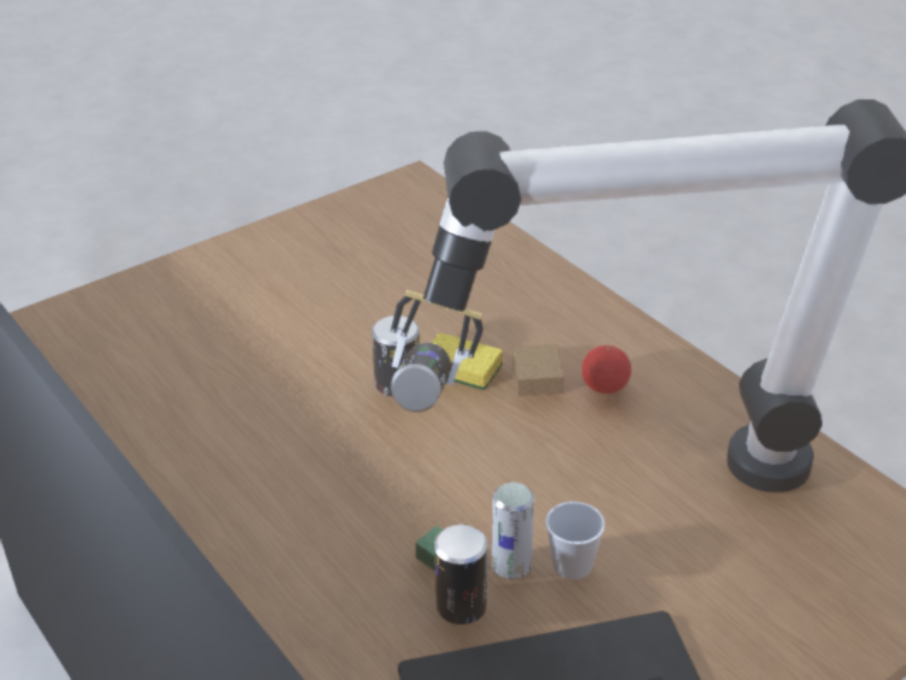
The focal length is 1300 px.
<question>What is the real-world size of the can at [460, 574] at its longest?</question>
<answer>0.4 ft</answer>
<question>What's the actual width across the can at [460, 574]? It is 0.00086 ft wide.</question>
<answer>That 0.00086 ft doesn't fit this picture. I'd estimate 0.2 ft.</answer>
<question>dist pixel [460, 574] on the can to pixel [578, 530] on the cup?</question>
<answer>0.7 ft</answer>
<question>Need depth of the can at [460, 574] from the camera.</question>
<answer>5.3 ft</answer>
